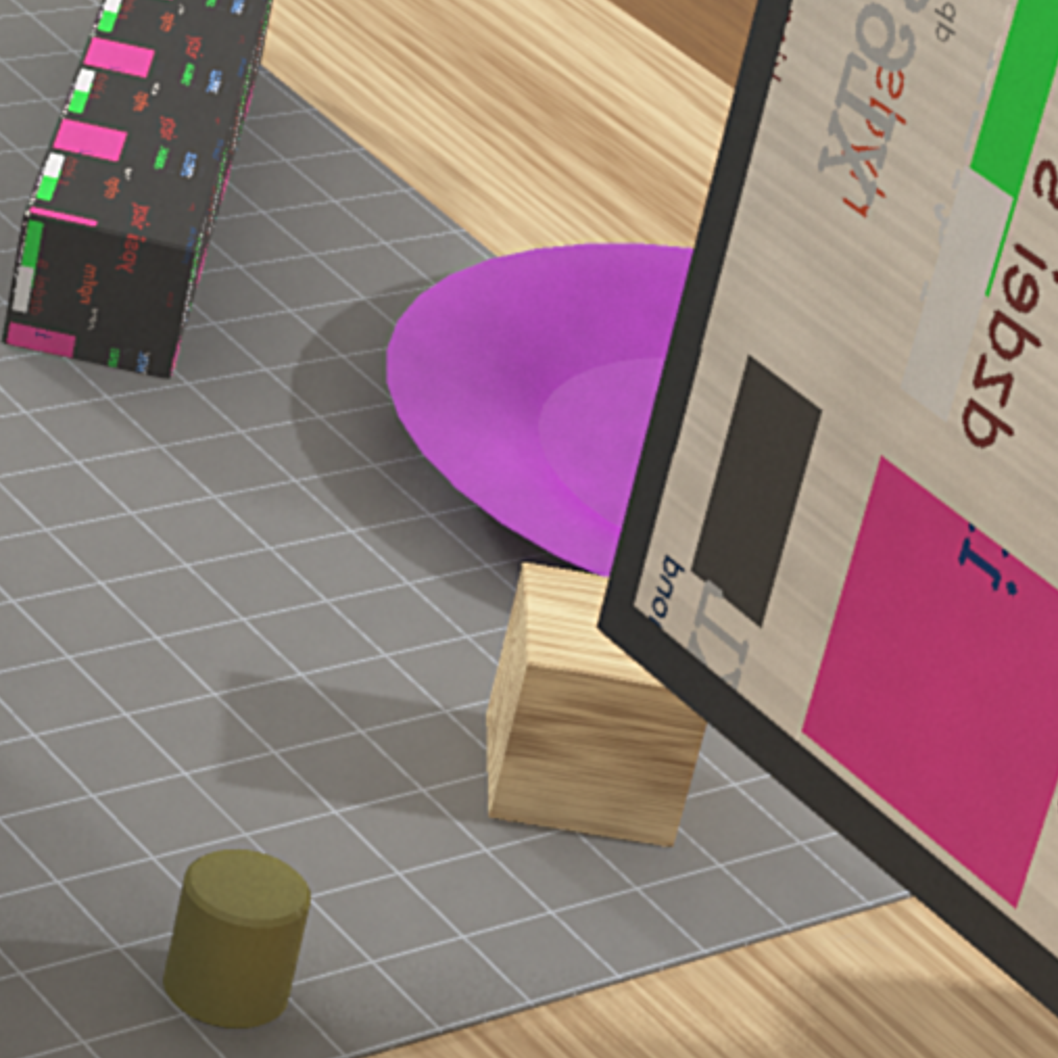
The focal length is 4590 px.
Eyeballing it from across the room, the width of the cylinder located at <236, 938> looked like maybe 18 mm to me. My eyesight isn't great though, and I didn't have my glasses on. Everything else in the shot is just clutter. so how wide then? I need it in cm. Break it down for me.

Depth ~ 91.1 cm
Opposite edges: (173, 924), (299, 952)
Size in pixels = sqrt((299 - 173)**2 + (952 - 924)**2) = 129 px
Real size = depth * size in pixels / focal length = 91.1 * 129 / 4590 = 2.6 cm
